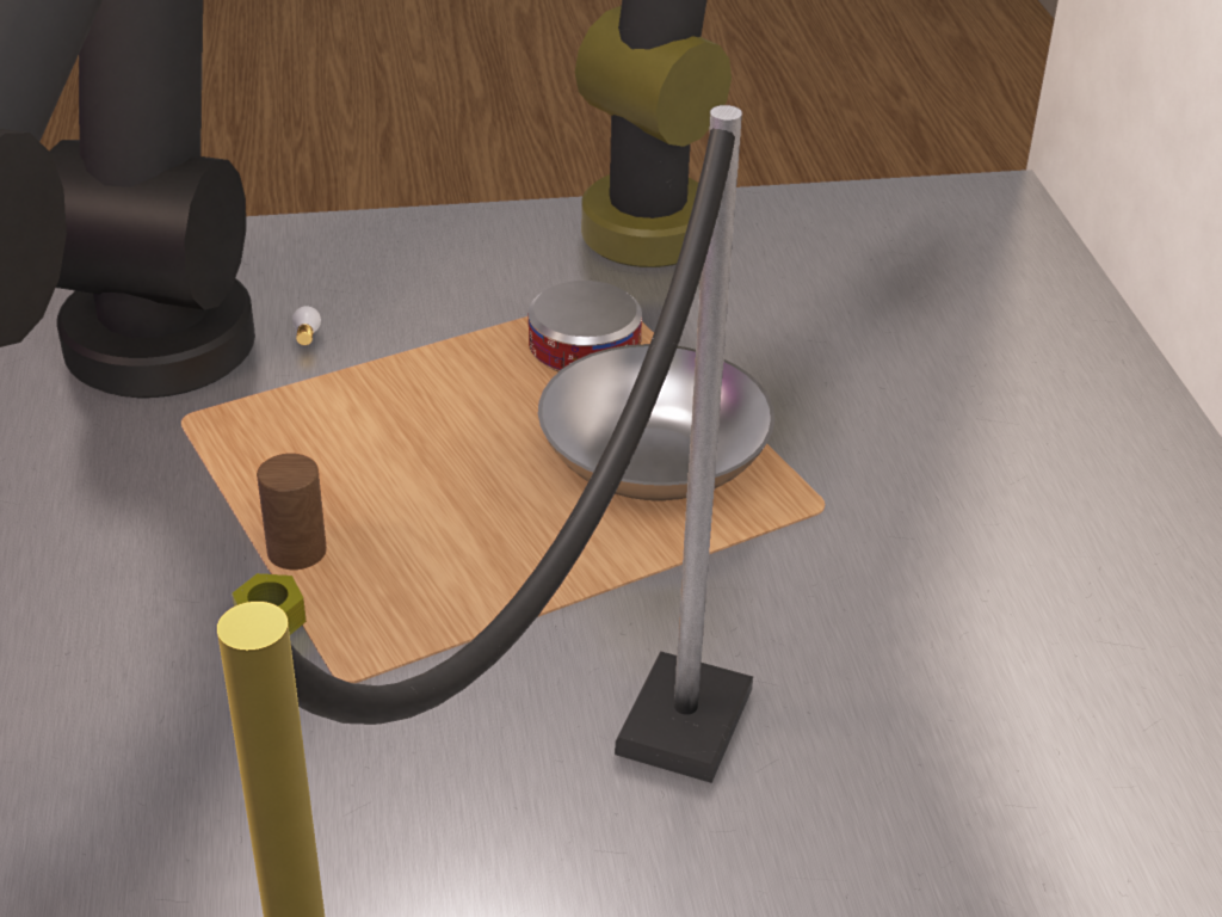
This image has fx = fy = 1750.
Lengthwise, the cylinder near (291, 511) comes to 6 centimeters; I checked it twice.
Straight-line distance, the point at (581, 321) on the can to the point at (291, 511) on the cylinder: 24 centimeters.
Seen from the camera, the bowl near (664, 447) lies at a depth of 98 centimeters.
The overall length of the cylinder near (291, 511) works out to 6 centimeters.
